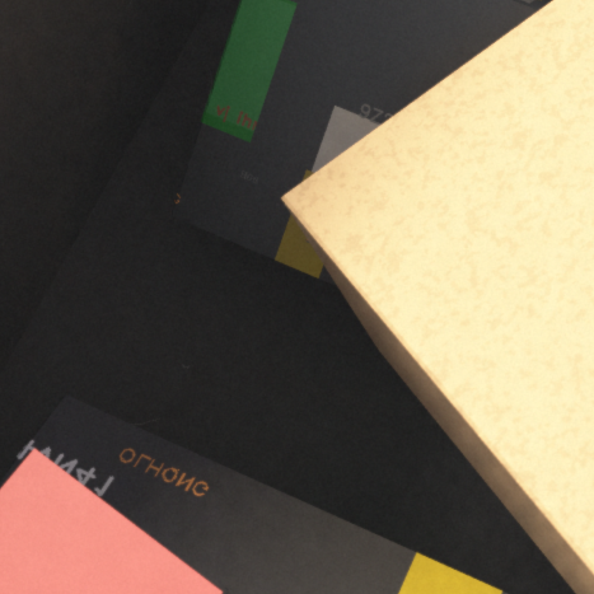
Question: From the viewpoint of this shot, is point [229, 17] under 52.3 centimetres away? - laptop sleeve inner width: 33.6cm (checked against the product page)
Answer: Yes.

